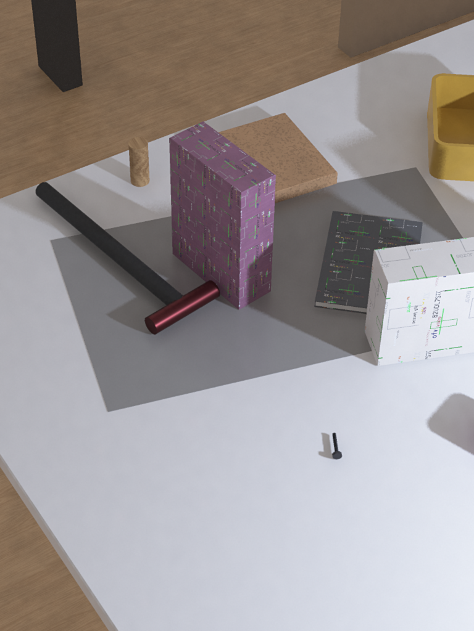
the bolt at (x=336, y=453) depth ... 1.62 metres
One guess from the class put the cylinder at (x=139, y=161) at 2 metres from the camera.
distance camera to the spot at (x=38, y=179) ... 3.09 metres
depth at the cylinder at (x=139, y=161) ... 1.96 metres
